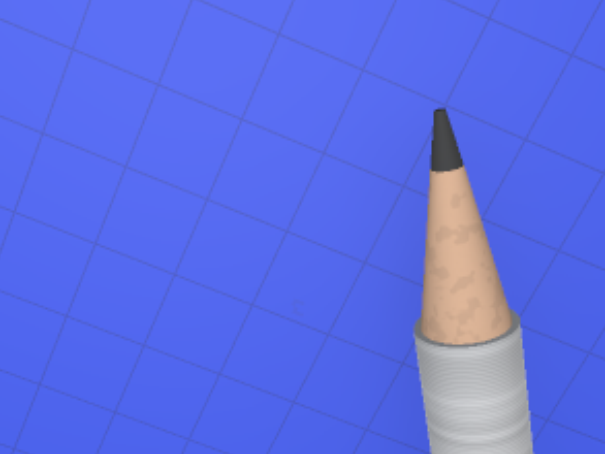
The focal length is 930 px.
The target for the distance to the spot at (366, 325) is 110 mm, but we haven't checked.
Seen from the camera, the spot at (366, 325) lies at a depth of 157 mm.
